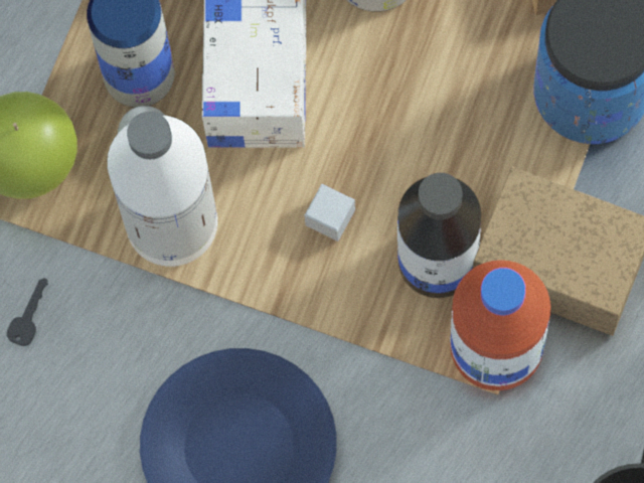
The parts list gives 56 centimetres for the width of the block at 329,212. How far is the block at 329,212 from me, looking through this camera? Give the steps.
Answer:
56 centimetres can't be right, so I'll go by the picture.
Actual size ≈ 3.0 cm
Edge pixels: (311, 203), (348, 221)
Apparent size = √((348 - 311)² + (221 - 203)²) = 41 px
Focal length ≈ 2990 px
Distance = focal length · actual size / apparent size = 2990 · 3.0 / 41 = 218.8 cm
